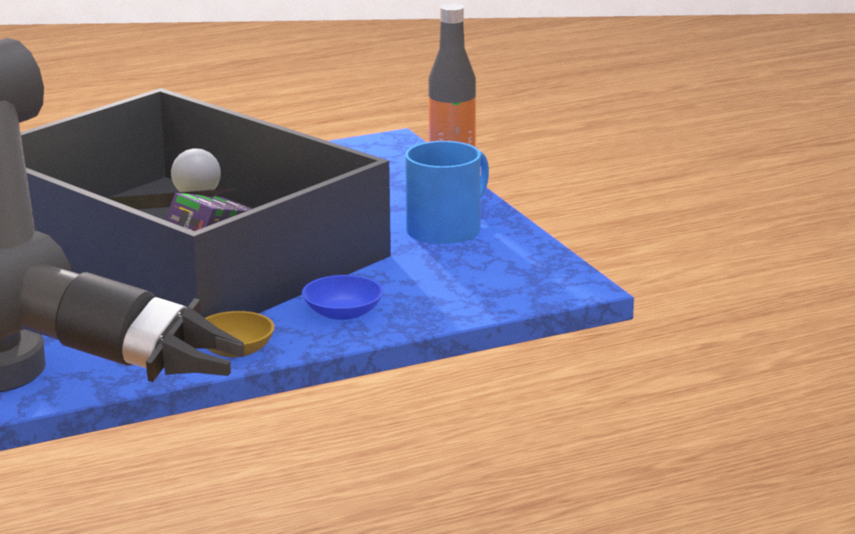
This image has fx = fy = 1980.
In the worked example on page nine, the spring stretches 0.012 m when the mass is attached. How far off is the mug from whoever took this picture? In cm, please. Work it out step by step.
Physical span ≈ 9.4 cm
Edge pixels: (405, 192), (483, 192)
Apparent span = 483 - 405 = 78 px
Depth = focal length * physical span / apparent span = 1980 * 9.4 / 78 = 238.6 cm
